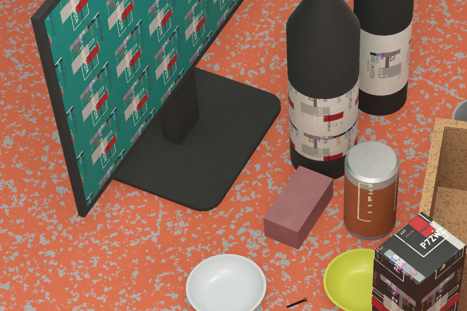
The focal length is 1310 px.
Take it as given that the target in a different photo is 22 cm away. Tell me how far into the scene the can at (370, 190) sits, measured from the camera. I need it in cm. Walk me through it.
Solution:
Actual size ≈ 6.5 cm
Edges: (343, 190), (397, 191)
Size in pixels = √((397 - 343)² + (191 - 190)²) = 54 px
Depth = focal length · actual size / size in pixels = 1310 · 6.5 / 54 = 157.7 cm
